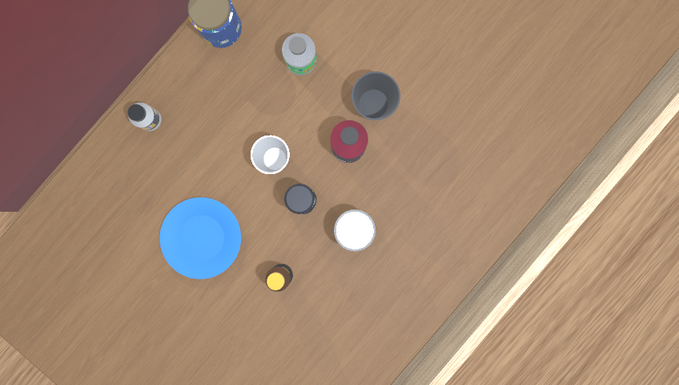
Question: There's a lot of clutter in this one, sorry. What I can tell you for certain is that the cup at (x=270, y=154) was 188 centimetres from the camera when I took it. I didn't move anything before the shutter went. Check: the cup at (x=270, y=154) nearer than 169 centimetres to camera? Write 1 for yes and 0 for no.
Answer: 0

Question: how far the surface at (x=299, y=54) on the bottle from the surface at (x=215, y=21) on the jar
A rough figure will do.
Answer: 21 centimetres.

